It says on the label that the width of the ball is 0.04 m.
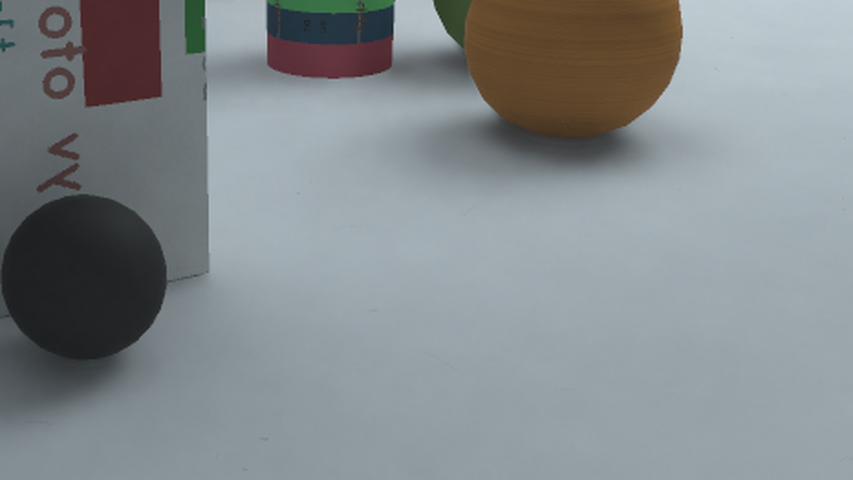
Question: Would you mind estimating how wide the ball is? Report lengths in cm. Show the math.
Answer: Real size = 4.0 cm (from the question)
No estimate is needed, so the answer is 4.0 cm.
